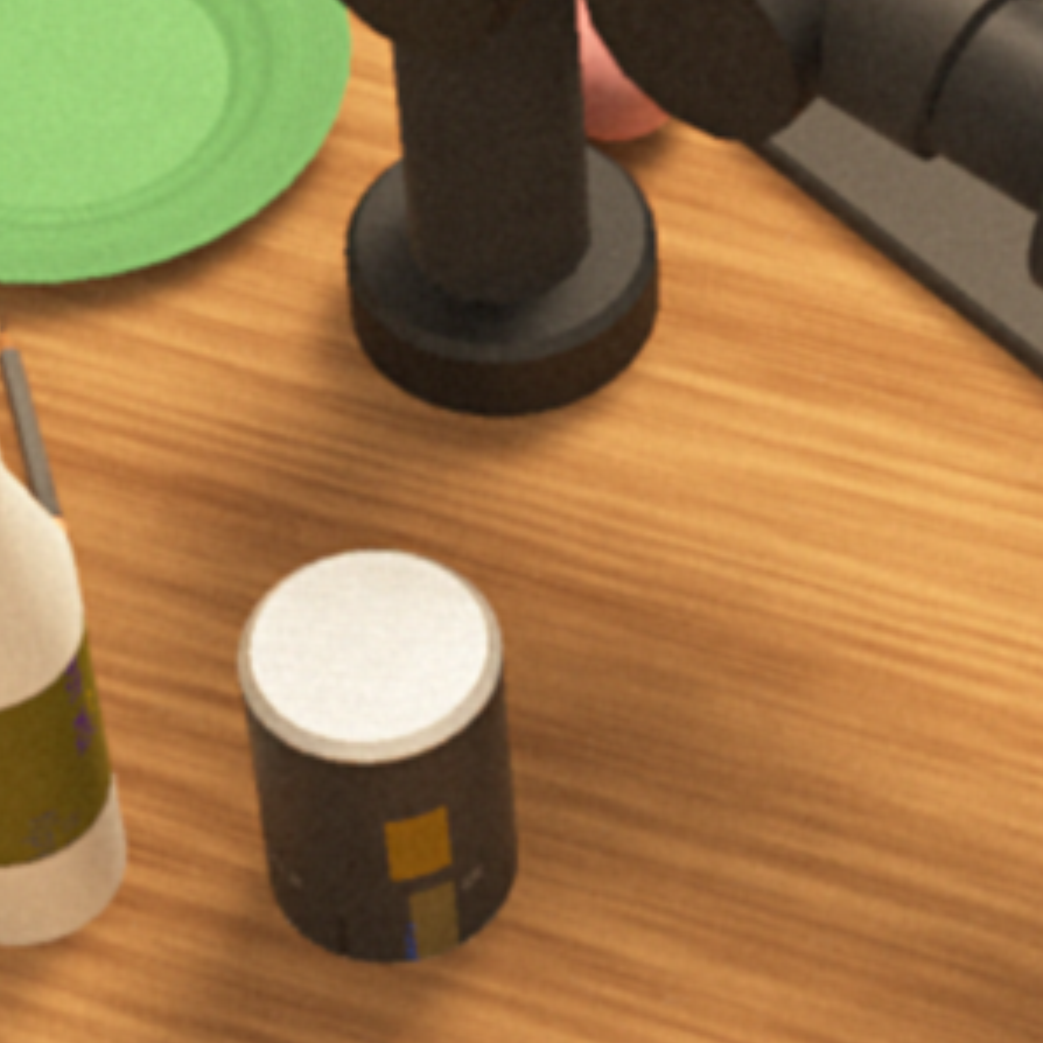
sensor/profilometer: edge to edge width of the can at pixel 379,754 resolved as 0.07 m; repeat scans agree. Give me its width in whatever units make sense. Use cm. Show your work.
True size = 7.0 cm (your figure)
There's nothing to calculate: the width is 7.0 cm.
